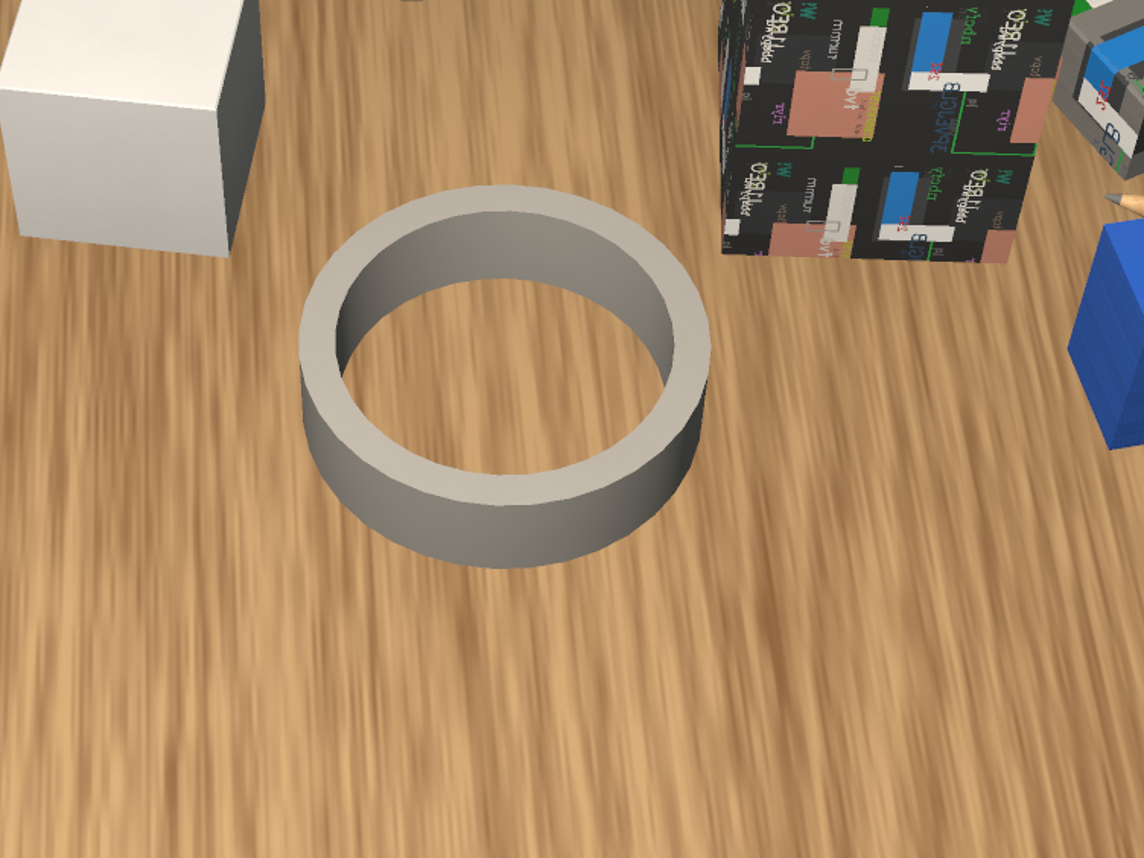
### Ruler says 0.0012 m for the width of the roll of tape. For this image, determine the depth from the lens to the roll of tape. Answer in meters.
Around 0.667 m.

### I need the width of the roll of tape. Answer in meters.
That 0.0012 m doesn't fit this picture. I'd estimate 0.09 m.

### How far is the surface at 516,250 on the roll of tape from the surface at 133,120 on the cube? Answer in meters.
Around 0.095 m.

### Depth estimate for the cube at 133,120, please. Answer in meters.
Around 0.646 m.

